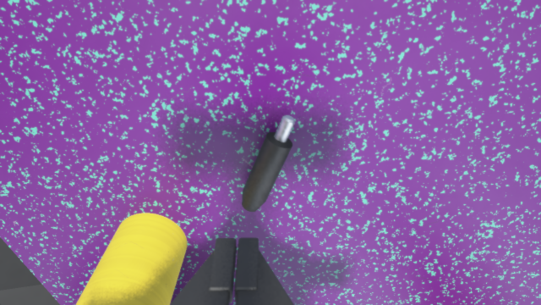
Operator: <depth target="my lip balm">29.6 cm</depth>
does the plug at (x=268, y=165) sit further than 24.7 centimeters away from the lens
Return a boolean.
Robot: False
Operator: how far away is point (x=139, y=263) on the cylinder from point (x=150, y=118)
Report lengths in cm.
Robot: 6.2 centimeters.
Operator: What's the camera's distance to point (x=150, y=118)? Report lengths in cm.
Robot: 16.1 centimeters.
